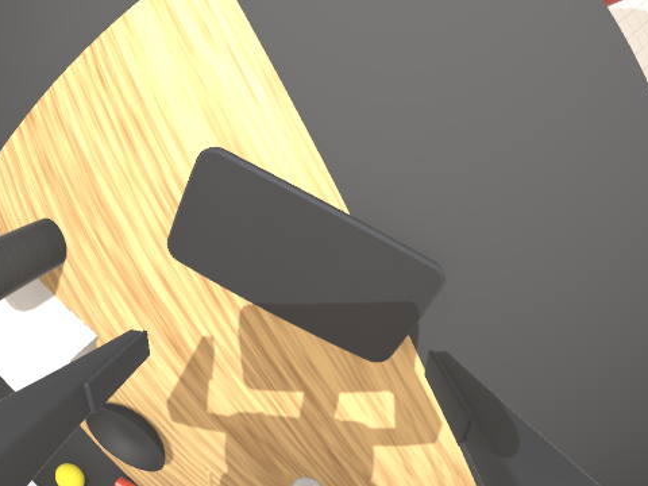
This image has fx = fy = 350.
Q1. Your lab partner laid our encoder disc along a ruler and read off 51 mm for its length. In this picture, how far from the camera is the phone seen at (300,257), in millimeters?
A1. Approximately 181 mm.

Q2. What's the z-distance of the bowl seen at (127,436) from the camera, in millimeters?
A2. Approximately 268 mm.

